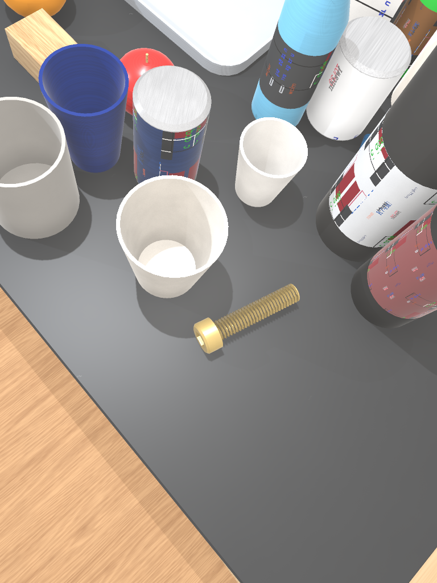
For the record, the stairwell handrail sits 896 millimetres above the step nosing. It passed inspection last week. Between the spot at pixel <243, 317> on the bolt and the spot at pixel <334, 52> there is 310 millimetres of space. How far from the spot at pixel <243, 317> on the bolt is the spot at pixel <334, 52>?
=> 310 millimetres
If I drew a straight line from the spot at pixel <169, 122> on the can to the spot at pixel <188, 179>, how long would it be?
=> 53 millimetres
